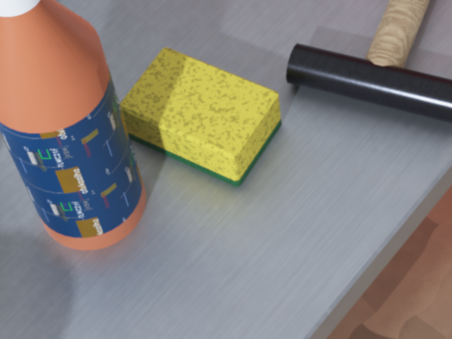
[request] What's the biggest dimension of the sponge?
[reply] close to 0.091m
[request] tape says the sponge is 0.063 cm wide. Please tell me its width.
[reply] 0.063 cm can't be right. It looks like about 0.063m.
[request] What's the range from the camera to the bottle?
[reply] Roughly 0.537m.
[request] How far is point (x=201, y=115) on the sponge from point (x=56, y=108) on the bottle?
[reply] Roughly 0.139m.
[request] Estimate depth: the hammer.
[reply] 0.686m or so.
